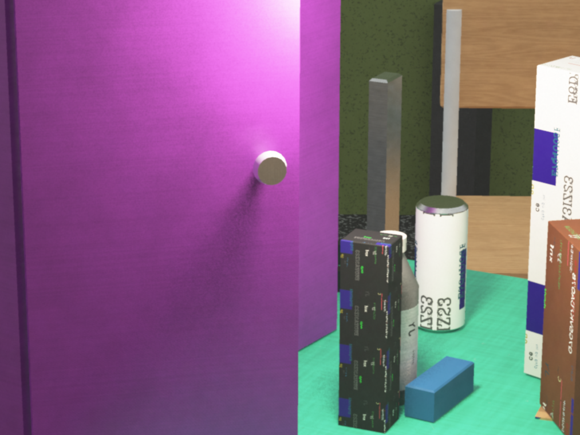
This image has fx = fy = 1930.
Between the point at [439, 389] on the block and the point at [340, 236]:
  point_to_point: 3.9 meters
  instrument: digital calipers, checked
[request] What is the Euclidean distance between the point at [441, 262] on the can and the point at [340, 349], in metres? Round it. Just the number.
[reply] 0.3
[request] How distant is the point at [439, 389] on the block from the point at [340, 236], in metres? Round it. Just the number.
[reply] 3.9
